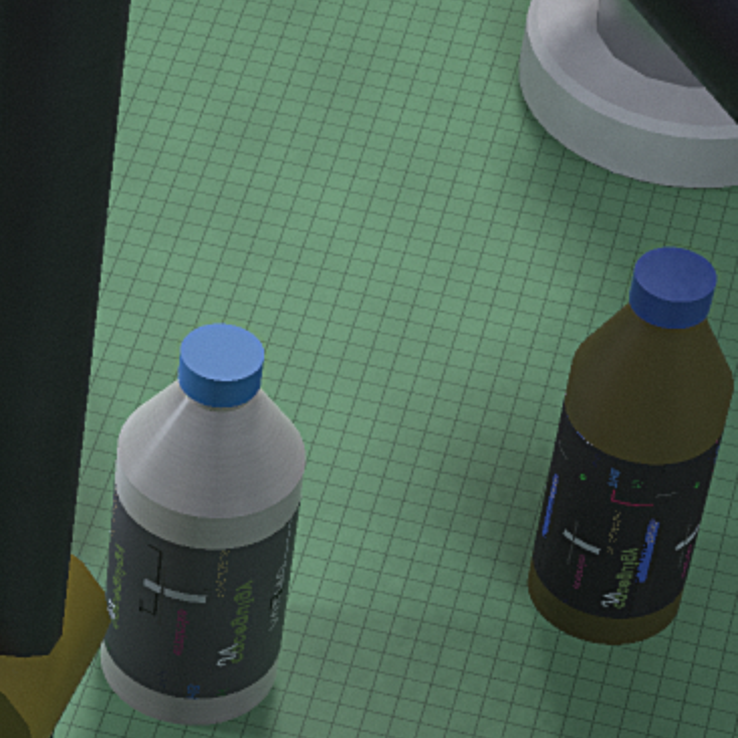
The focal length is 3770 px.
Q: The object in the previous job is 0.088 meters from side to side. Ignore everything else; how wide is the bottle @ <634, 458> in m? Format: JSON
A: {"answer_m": 0.06}
